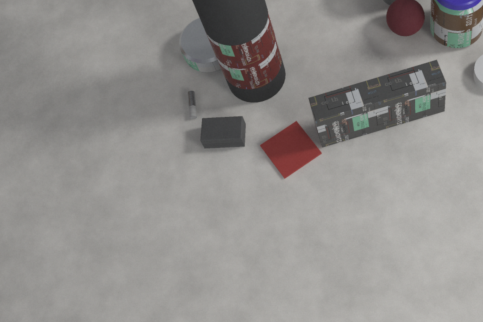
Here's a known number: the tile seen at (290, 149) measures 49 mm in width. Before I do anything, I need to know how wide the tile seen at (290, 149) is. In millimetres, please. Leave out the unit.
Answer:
49
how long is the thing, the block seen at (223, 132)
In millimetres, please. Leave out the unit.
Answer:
49
